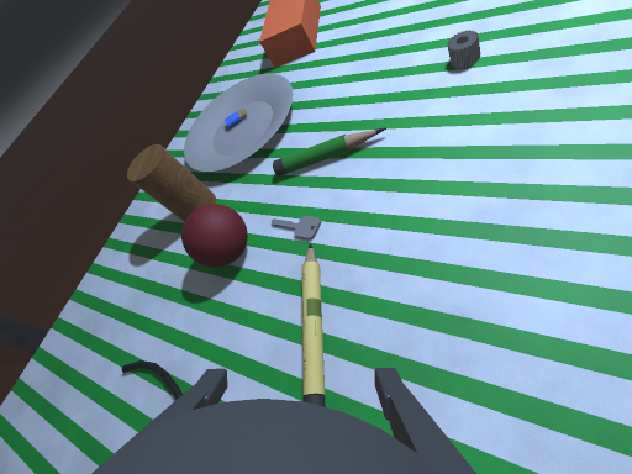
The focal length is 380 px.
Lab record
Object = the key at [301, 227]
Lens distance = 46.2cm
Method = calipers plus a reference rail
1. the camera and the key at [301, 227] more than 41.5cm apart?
Yes
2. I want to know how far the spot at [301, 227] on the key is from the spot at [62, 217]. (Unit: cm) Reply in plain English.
I get 375.5cm.
